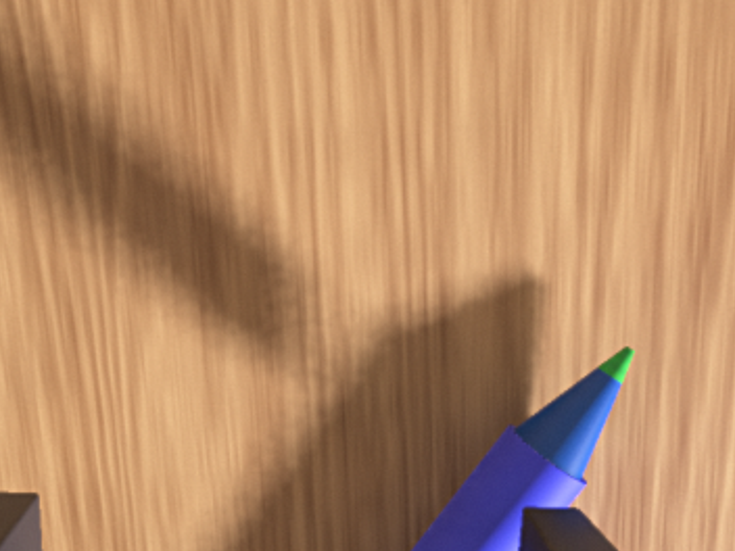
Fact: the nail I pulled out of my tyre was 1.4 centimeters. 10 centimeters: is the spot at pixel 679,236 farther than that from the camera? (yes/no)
yes

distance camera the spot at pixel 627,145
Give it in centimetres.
13.3 centimeters

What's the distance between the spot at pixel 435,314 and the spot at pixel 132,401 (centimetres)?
6.2 centimeters

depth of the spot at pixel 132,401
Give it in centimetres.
13.1 centimeters

